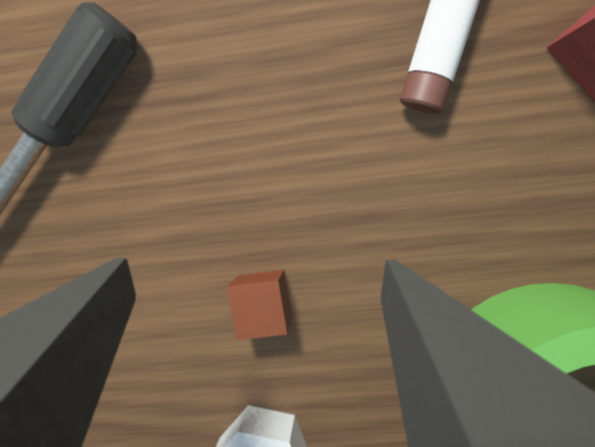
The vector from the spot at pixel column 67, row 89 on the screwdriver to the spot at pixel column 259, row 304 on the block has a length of 11.3 centimetres.
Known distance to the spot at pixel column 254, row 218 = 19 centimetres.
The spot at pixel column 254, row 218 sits 19 centimetres from the camera.
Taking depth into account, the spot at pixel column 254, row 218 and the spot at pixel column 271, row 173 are 2.2 centimetres apart.
